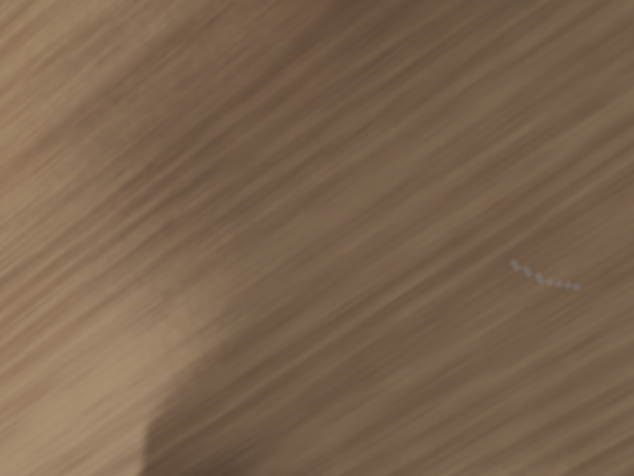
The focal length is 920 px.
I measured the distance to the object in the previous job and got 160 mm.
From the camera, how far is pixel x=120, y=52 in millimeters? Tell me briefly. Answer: In camera coordinates, pixel x=120, y=52 has a depth of 107 mm.
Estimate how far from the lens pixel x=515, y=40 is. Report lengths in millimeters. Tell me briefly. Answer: The range from the camera to pixel x=515, y=40 is 101 mm.
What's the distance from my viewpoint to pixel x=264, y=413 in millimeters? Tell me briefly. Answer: The camera is separated from pixel x=264, y=413 by 107 mm.
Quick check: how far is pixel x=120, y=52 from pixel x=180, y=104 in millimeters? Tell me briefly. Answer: Taking depth into account, pixel x=120, y=52 and pixel x=180, y=104 are 9 mm apart.
